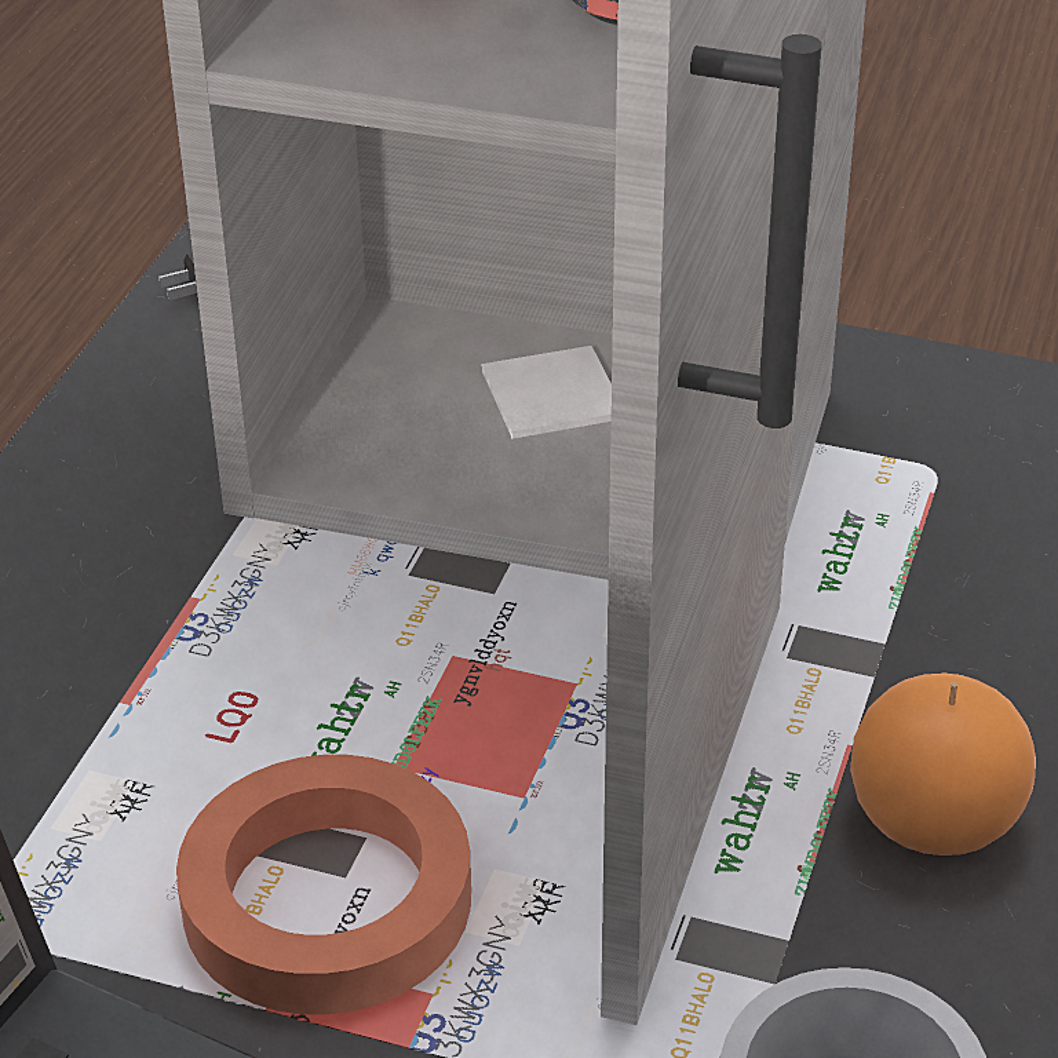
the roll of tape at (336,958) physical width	4.4 inches
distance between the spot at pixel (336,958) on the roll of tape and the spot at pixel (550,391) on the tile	14.4 inches
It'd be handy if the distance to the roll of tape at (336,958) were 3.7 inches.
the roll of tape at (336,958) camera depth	34.6 inches
